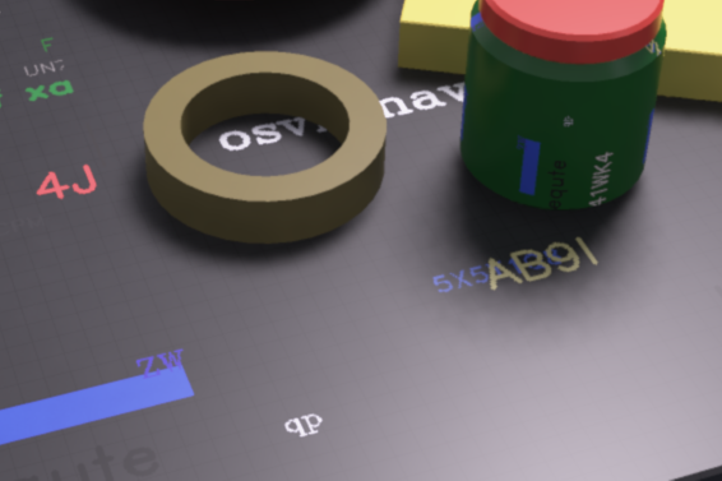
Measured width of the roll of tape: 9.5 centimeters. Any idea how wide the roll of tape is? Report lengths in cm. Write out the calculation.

Actual size = 9.5 cm (your figure)
There's nothing to calculate: the width is 9.5 cm.
